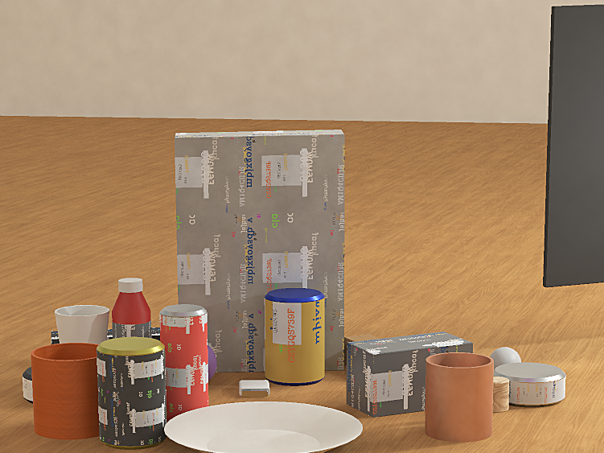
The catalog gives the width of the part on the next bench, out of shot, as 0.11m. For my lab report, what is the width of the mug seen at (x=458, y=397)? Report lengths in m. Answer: ~0.07m.
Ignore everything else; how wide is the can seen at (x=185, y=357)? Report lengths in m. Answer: ~0.05m.
